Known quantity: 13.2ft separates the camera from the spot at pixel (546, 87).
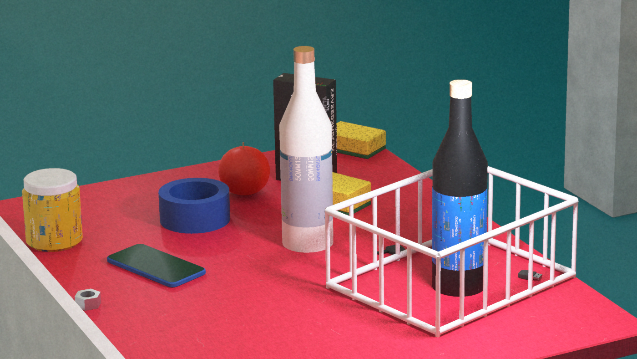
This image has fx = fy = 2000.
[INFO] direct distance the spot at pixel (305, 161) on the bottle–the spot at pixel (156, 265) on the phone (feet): 0.6
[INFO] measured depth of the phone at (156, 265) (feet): 7
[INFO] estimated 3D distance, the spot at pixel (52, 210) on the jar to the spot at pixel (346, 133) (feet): 1.4
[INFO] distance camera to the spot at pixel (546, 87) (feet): 13.2
